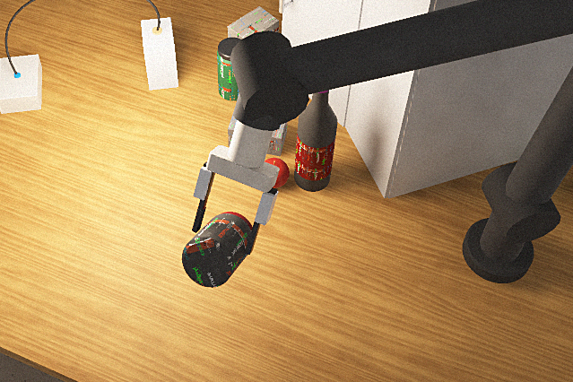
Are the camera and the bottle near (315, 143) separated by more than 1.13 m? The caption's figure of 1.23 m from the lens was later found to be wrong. Yes
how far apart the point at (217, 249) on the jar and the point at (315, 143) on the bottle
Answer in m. 0.38 m
